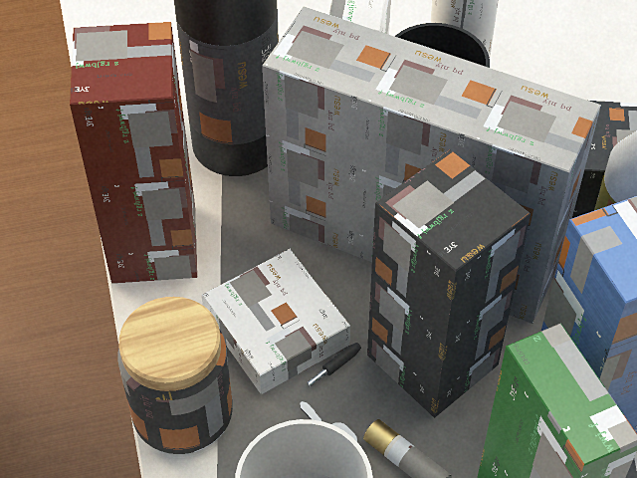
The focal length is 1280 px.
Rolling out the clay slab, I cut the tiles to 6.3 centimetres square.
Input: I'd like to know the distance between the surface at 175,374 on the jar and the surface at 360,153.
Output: 20.7 centimetres
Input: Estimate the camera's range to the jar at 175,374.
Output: 82.1 centimetres
